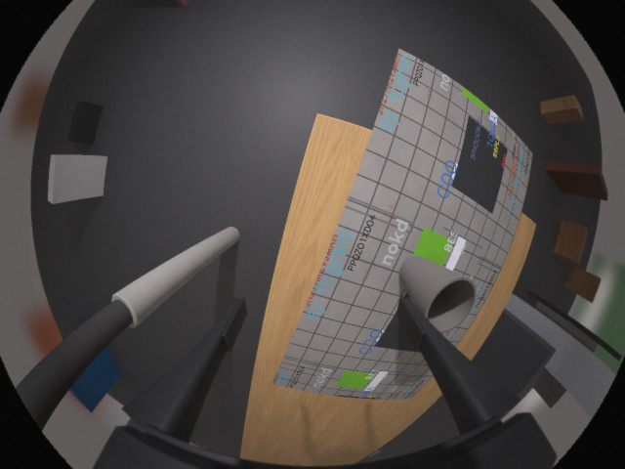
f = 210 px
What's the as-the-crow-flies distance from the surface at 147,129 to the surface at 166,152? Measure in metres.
Looks like 0.258 m.
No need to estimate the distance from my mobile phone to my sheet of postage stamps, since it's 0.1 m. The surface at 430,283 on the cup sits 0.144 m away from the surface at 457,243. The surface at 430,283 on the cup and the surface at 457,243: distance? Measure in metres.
You said it's 0.144 m.
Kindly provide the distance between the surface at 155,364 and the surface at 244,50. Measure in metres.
2.638 m
